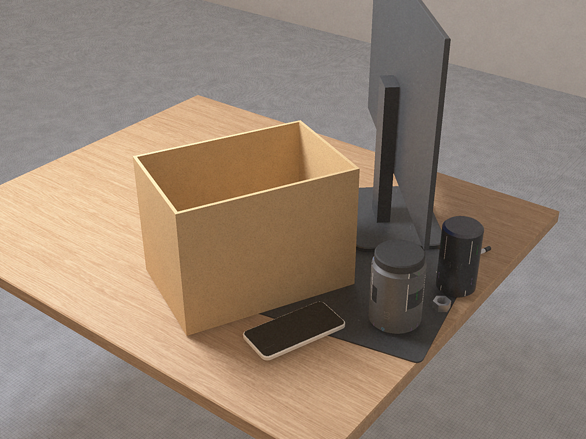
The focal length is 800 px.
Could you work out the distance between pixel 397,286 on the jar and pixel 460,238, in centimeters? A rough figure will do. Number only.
15
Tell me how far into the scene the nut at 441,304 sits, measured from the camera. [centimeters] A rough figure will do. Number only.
129
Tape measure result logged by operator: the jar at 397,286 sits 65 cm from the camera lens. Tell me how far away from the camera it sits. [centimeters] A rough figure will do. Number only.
65
